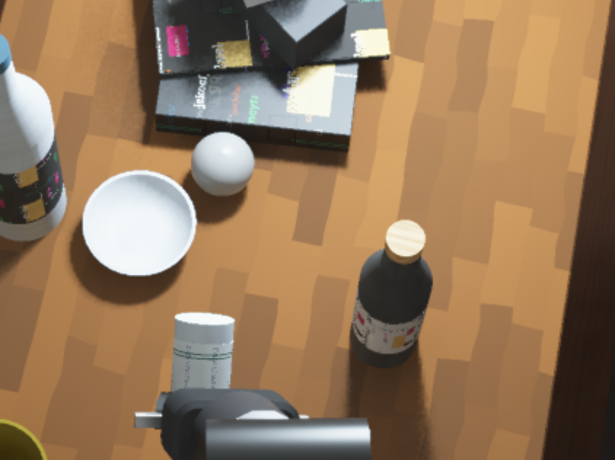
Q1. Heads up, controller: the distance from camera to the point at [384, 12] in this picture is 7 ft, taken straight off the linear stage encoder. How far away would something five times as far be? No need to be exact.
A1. 35 ft

